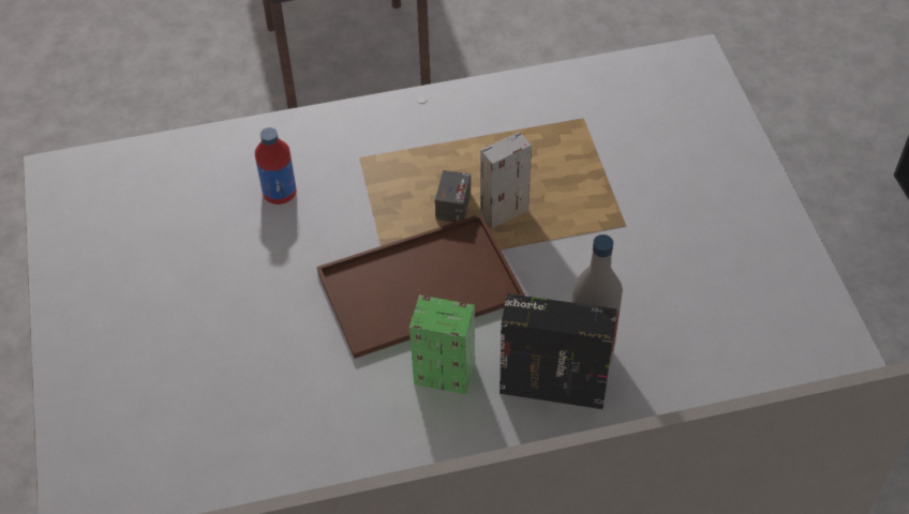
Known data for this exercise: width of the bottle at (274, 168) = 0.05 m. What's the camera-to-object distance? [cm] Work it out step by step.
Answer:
Real span = 5.0 cm (given)
Endpoints: (257, 169), (292, 162)
Apparent span = √((292 − 257)² + (169 − 162)²) = 36 px
Focal length ≈ 1310 px
Distance = focal length × real span / apparent span = 1310 × 5.0 / 36 = 181.9 cm
